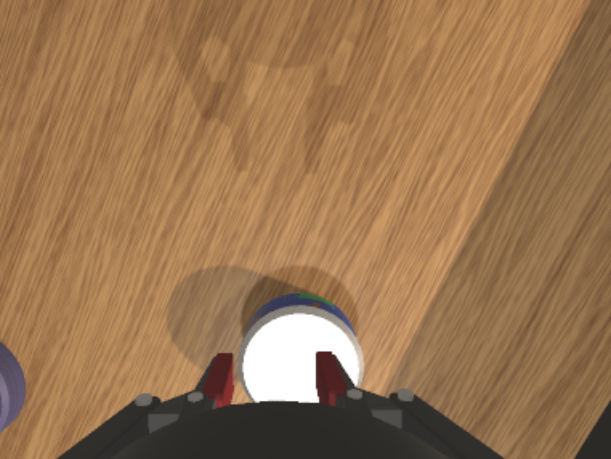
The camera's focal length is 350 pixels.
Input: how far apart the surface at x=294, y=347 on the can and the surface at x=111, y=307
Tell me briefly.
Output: Close to 14.6 cm.
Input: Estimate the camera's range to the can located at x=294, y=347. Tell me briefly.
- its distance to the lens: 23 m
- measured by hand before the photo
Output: About 23.2 cm, going by the photo. Is 23 m a typo?
